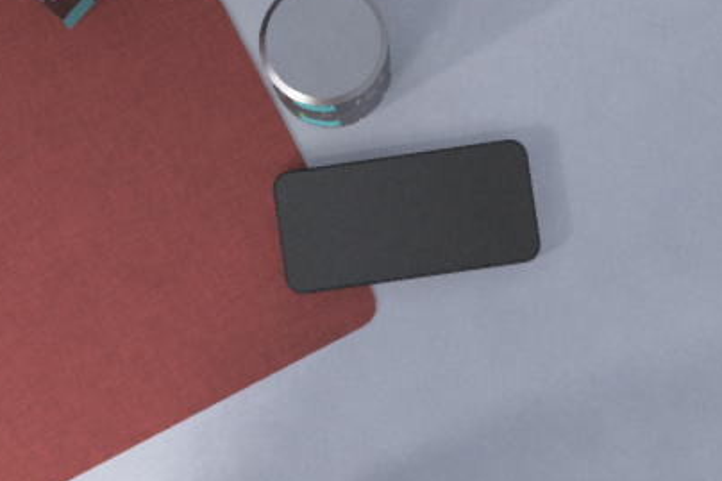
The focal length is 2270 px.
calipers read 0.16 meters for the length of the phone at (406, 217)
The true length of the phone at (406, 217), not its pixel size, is 0.16 meters.
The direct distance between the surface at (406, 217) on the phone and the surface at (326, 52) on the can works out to 0.14 meters.
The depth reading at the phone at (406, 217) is 1.41 meters.
